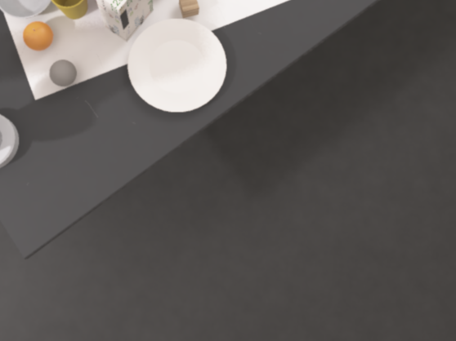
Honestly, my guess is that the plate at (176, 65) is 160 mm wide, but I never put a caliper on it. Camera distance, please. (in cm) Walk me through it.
Real span ≈ 20.8 cm
Opposite edges: (128, 65), (225, 65)
Apparent span = 225 - 128 = 97 px
Focal length ≈ 520 px
Depth = focal length * real span / apparent span = 520 * 20.8 / 97 = 111.5 cm
